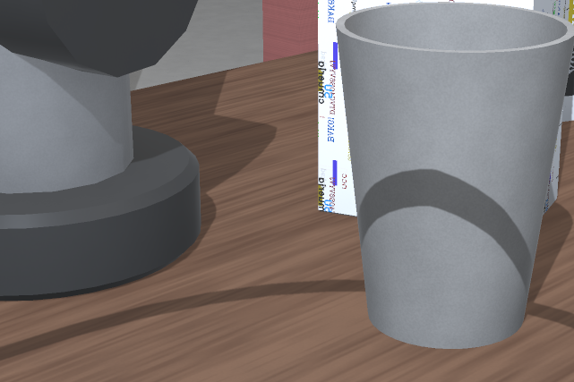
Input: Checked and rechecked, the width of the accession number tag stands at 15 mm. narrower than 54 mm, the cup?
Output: no
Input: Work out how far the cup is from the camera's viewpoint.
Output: 413 mm
